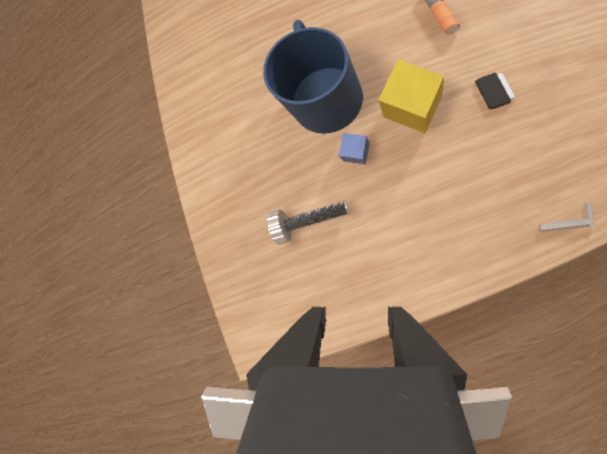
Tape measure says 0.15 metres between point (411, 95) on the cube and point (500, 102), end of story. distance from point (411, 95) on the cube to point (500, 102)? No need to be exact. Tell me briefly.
It comes to 0.15 metres.

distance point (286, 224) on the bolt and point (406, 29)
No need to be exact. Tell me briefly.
0.38 metres

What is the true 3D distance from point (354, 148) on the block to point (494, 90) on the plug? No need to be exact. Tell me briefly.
I get 0.24 metres.

